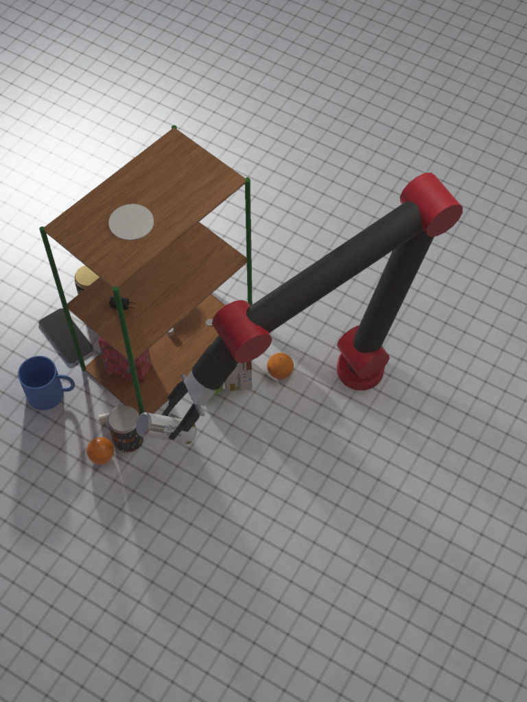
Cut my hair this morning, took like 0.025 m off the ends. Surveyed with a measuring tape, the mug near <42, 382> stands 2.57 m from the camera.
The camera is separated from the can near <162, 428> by 2.24 m.
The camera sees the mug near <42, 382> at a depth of 2.57 m.
